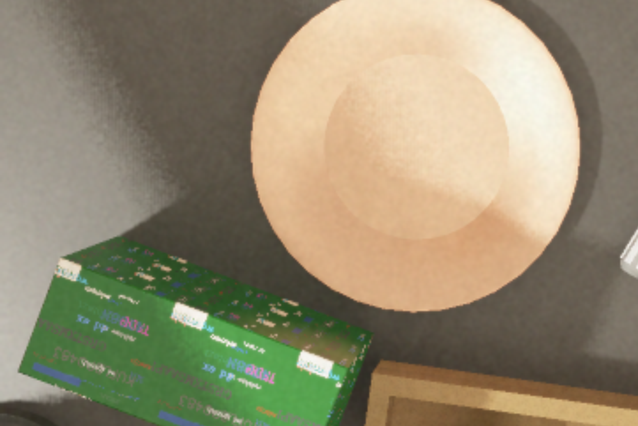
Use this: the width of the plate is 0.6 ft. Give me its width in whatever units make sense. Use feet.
0.6 ft
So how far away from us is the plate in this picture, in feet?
5.6 ft
